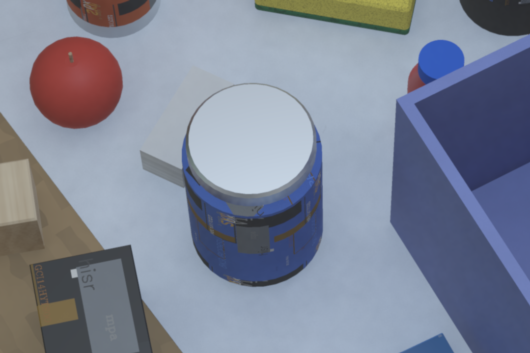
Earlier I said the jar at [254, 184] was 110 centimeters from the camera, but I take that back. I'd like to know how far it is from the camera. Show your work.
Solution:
True size ~ 8.7 cm
Opposite edges: (185, 186), (322, 183)
Size in the image = sqrt((322 - 185)**2 + (186 - 183)**2) = 137 px
Focal length ~ 2230 px
Distance = focal length * true size / size in the image = 2230 * 8.7 / 137 = 141.6 cm
